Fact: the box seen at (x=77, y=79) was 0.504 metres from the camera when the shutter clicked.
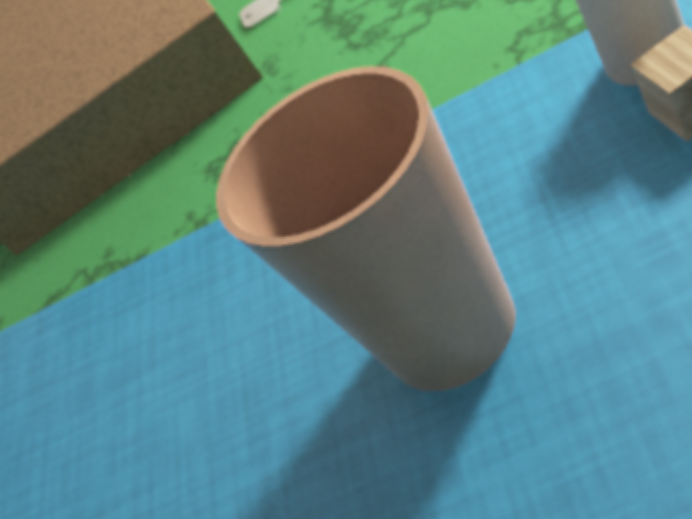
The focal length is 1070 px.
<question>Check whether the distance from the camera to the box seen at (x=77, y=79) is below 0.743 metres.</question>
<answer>yep</answer>
